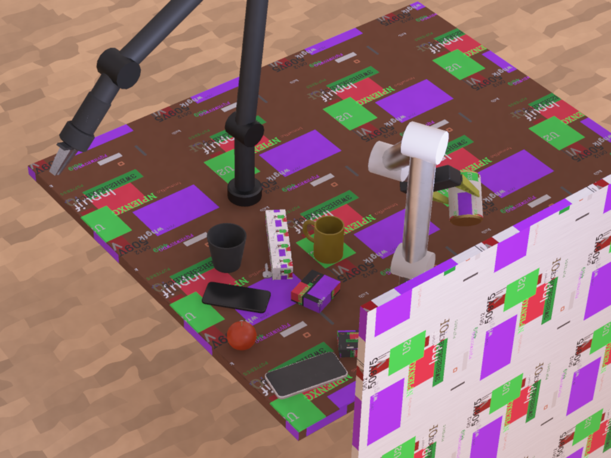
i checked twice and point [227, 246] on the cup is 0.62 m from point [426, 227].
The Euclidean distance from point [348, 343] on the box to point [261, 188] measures 0.61 m.
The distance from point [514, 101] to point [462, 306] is 1.41 m.
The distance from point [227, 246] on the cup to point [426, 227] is 0.62 m.
